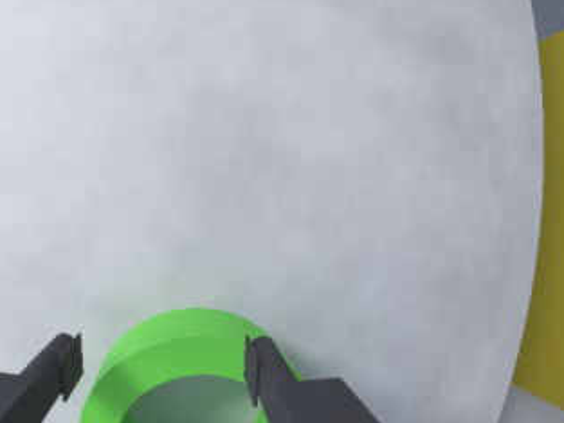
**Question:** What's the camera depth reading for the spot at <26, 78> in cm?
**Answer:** ~18.5 centimetres

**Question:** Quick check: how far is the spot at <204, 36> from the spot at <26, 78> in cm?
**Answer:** ~10.1 centimetres

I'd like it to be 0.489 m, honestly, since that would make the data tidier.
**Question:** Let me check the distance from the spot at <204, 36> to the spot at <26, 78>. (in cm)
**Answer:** ~10.1 centimetres

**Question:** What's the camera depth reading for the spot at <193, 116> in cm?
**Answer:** ~20.9 centimetres

